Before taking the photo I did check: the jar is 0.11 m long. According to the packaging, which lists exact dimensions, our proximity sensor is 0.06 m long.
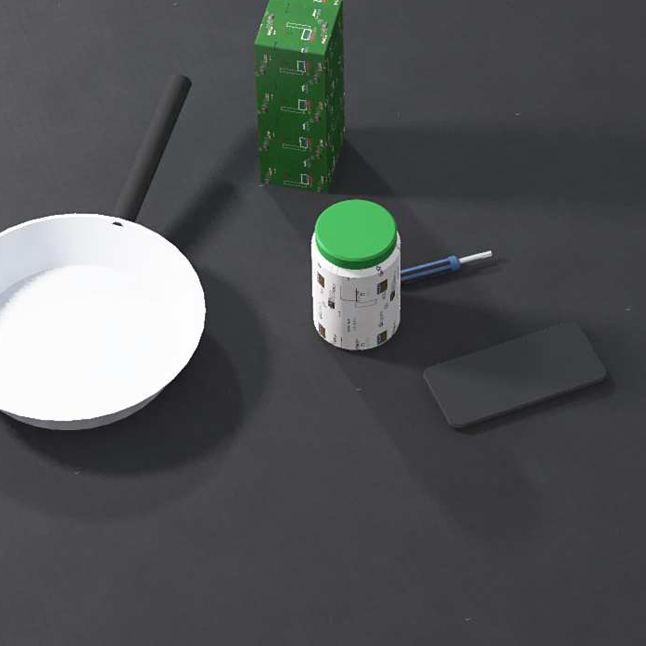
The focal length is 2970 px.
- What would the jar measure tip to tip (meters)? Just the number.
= 0.11
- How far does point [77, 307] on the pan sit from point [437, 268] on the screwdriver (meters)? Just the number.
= 0.26
